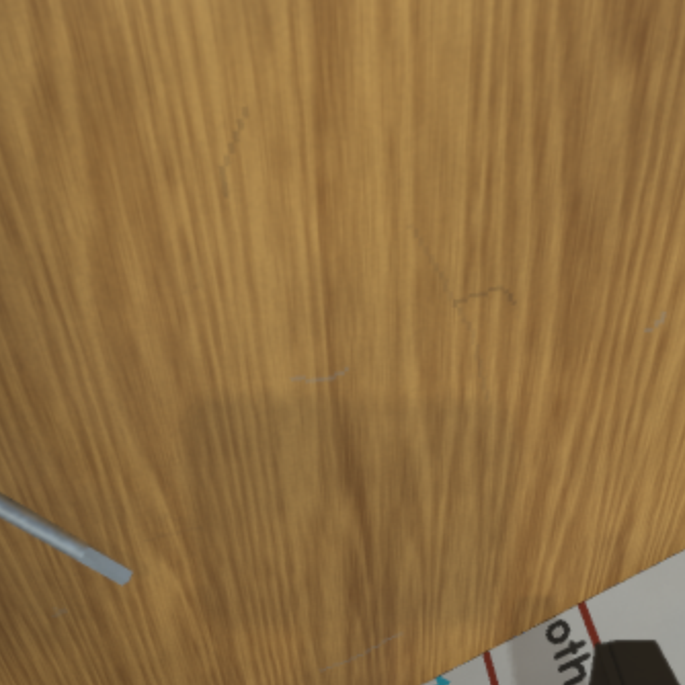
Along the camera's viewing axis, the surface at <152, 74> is 11 centimetres out.
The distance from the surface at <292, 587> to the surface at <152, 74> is 10 centimetres.
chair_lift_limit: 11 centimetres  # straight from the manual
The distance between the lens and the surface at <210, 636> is 18 centimetres.
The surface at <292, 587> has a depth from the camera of 18 centimetres.
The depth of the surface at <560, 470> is 16 centimetres.
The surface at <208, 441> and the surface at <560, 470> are 6 centimetres apart.
